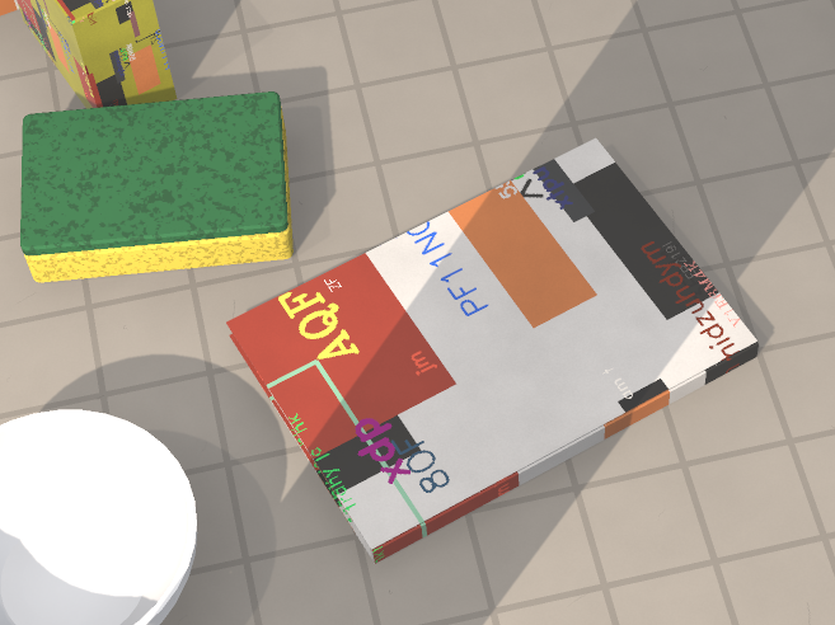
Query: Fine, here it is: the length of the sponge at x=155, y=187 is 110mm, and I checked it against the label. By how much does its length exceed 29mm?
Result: 81mm
